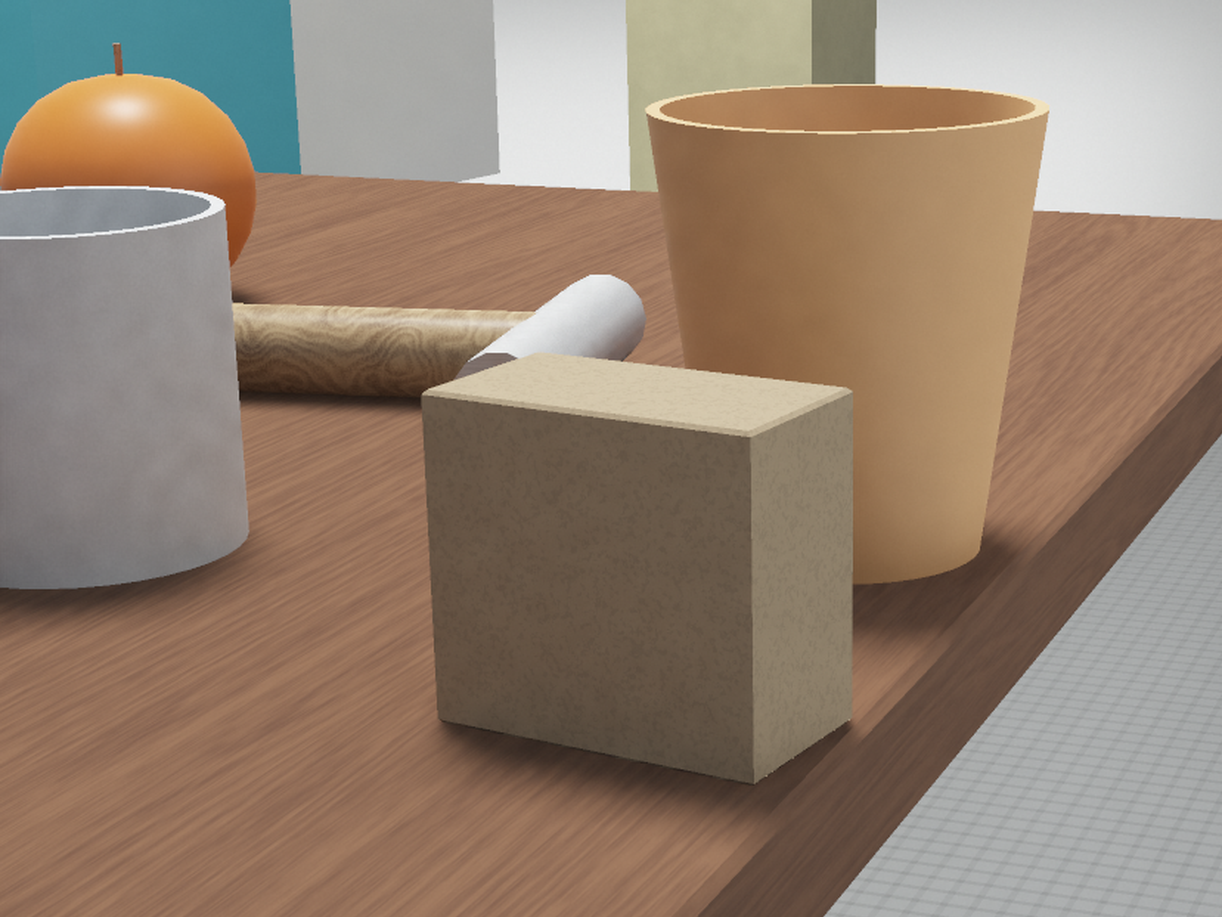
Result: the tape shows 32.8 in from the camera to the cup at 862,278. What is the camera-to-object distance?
32.8 in.
